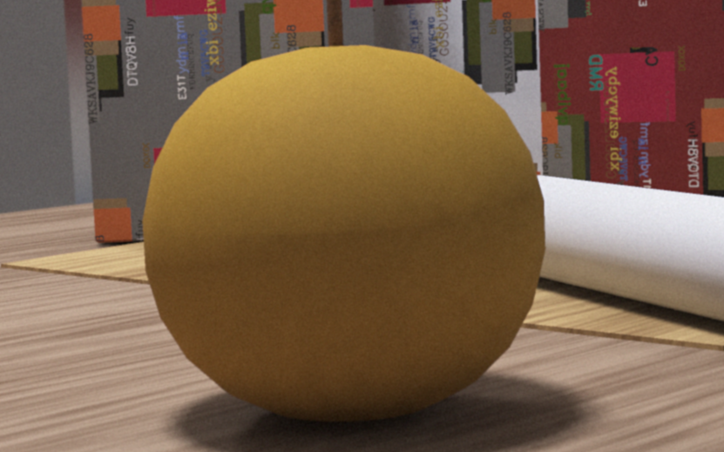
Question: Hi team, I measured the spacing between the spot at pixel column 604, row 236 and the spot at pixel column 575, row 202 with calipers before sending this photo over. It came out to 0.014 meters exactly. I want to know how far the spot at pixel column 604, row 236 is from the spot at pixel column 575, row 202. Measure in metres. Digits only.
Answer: 0.014

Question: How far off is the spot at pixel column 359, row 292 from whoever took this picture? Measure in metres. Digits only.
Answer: 0.173

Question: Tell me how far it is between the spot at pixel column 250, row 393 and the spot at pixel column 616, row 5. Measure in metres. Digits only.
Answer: 0.22

